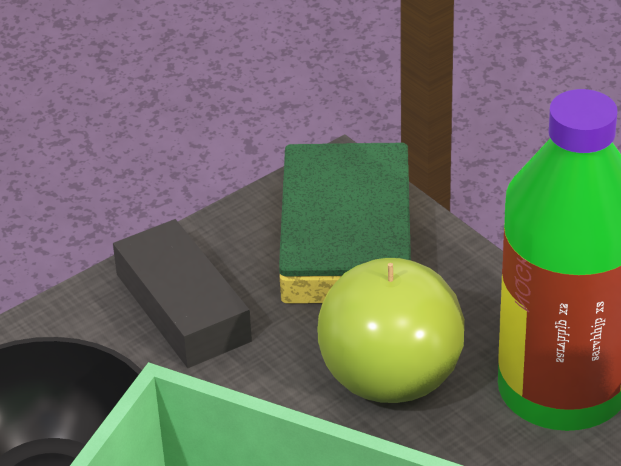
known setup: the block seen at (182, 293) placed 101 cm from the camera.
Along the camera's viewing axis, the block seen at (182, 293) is 101 cm out.
